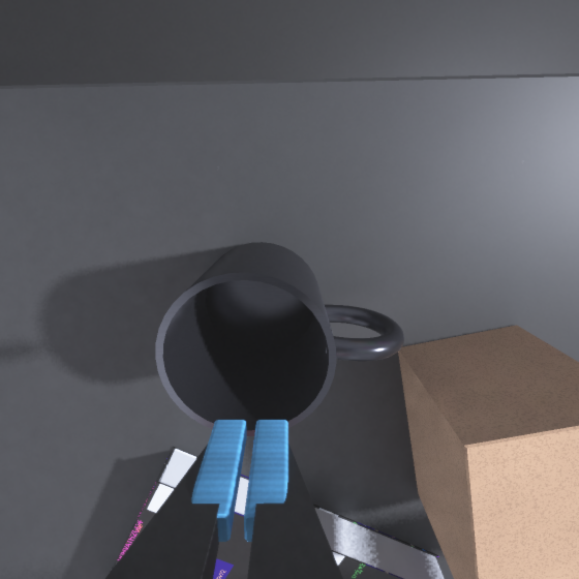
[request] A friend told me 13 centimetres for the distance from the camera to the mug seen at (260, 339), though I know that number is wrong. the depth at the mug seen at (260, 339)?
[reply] Roughly 21.5 centimetres from the viewpoint.
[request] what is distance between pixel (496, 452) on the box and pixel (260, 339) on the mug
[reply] Around 13.1 centimetres.
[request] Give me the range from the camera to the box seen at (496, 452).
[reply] 13.6 centimetres.
